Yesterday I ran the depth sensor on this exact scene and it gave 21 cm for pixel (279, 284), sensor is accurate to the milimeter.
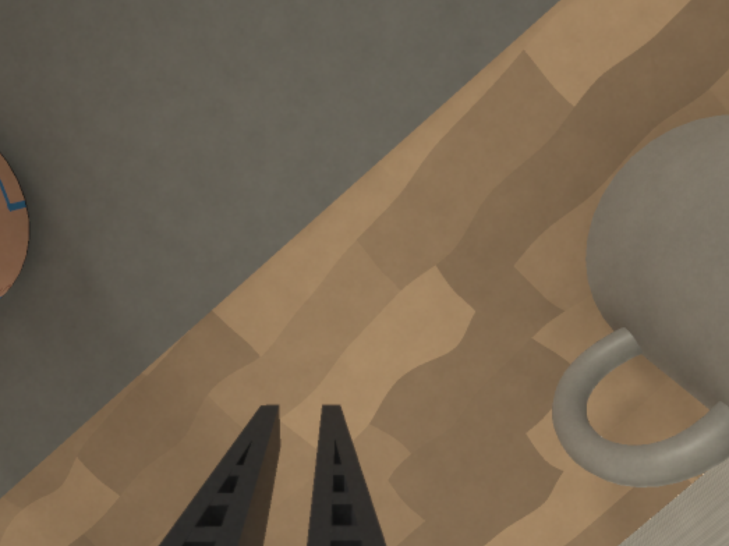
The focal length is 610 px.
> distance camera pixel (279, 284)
21 cm.
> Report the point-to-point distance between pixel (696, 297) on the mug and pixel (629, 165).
7 cm.
